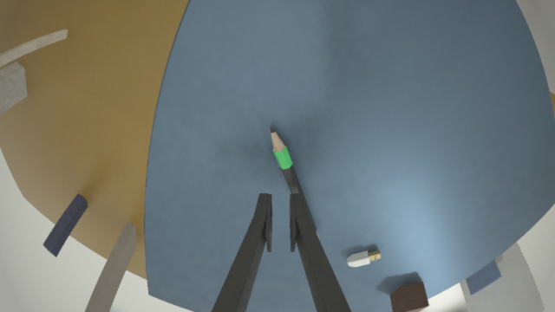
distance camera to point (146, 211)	17.4 cm
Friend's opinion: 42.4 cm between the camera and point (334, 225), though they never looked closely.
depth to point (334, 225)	16.4 cm
